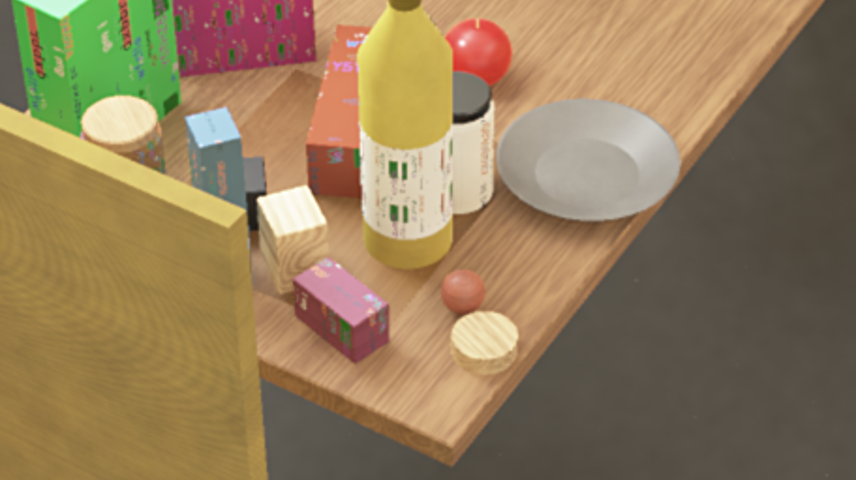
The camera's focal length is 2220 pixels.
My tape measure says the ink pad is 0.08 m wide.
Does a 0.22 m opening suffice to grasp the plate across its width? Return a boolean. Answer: True
